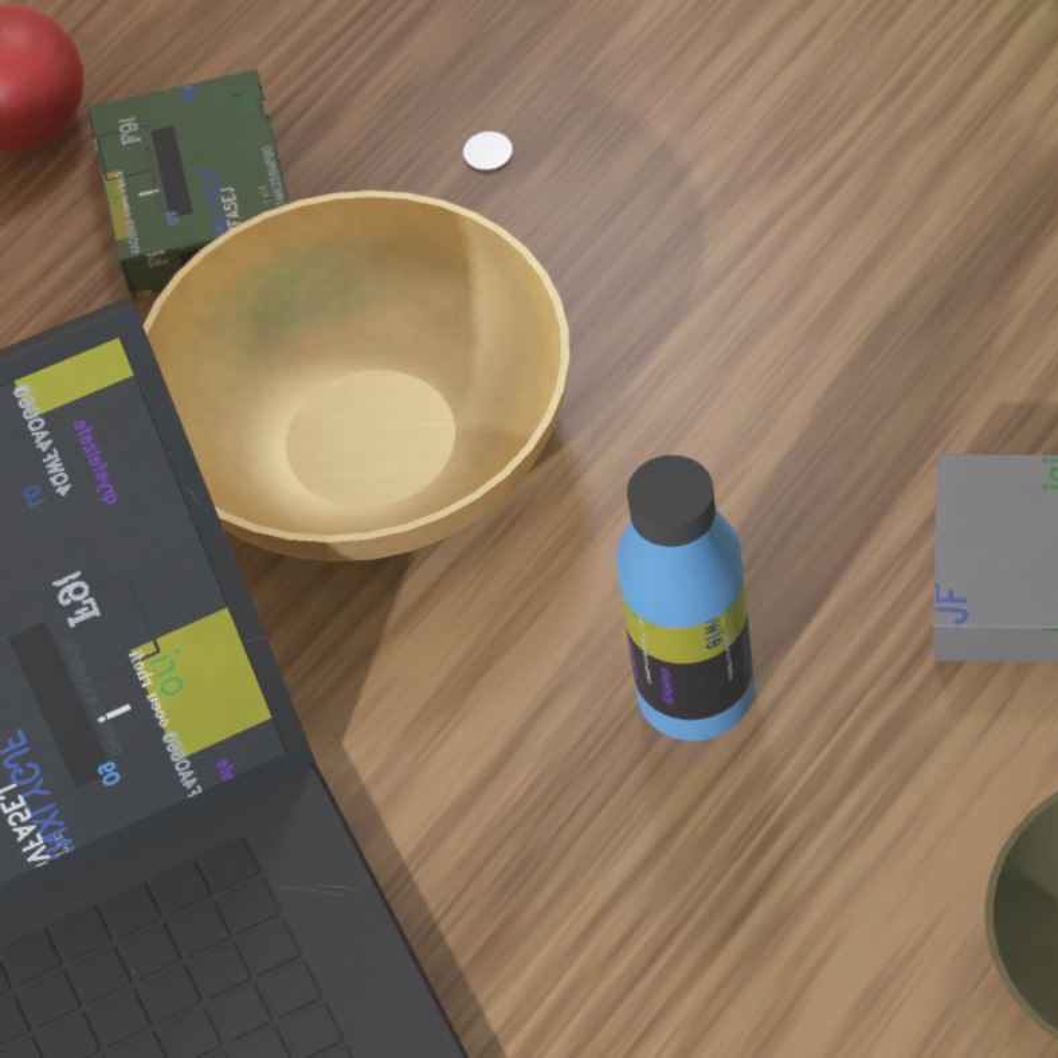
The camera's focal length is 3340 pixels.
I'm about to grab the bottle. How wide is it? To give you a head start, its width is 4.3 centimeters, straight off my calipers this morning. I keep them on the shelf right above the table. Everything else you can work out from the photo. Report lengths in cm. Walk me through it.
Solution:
True size = 4.3 cm (as stated)
Answer: 4.3 cm
